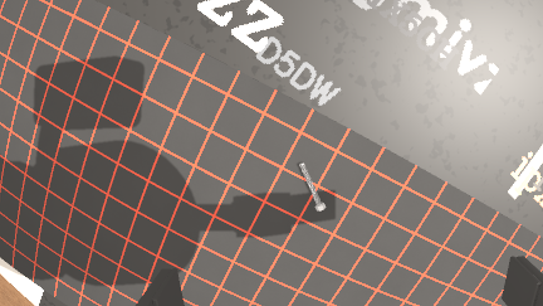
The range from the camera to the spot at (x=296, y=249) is 0.206 m.
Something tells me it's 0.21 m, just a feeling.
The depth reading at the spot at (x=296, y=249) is 0.206 m.
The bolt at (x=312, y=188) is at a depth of 0.193 m.
